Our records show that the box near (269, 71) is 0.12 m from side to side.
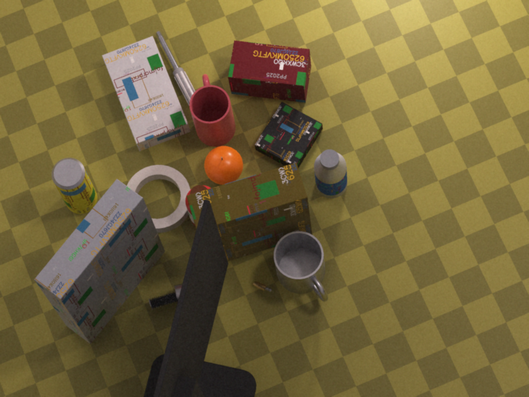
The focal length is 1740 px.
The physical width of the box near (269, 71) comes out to 0.12 m.
